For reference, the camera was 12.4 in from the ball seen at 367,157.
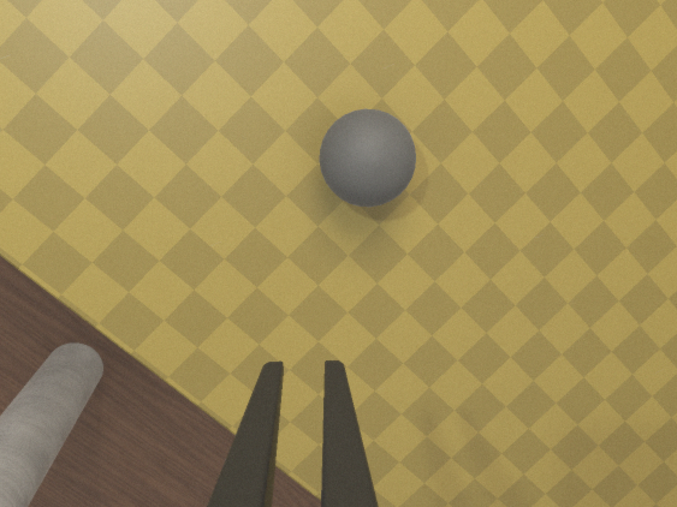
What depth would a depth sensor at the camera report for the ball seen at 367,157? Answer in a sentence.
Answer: The range from the camera to the ball seen at 367,157 is 12.4 in.
